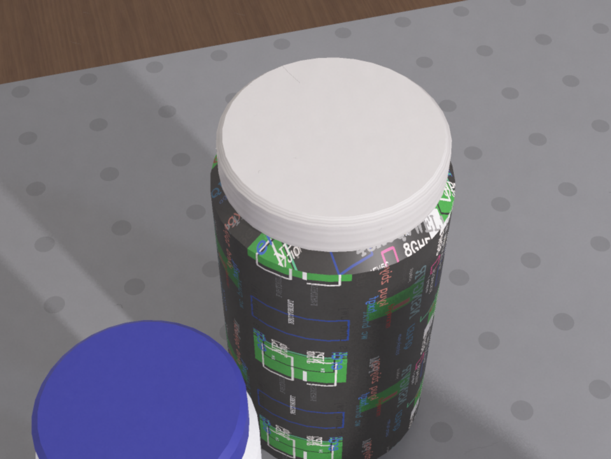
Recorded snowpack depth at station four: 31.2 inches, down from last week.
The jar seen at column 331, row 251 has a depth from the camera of 11.4 inches.
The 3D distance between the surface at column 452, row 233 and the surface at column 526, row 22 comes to 6.5 inches.
